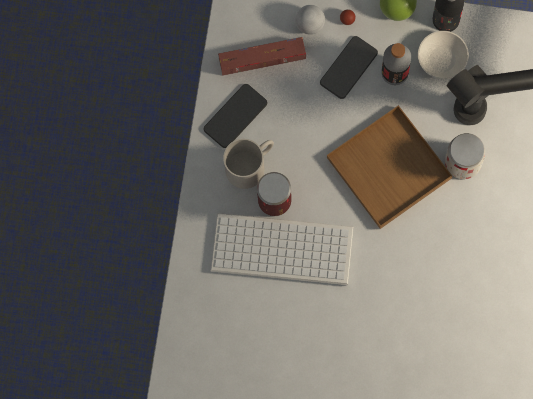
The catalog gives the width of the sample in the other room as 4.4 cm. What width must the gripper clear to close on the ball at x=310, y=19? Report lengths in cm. 6
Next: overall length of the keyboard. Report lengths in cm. 30
